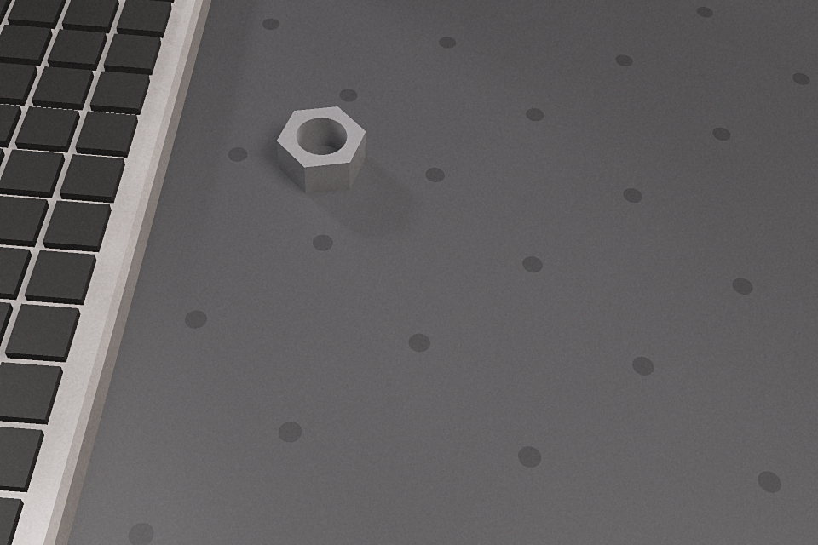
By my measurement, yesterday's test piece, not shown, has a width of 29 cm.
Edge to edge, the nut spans 3 cm.
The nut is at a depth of 34 cm.
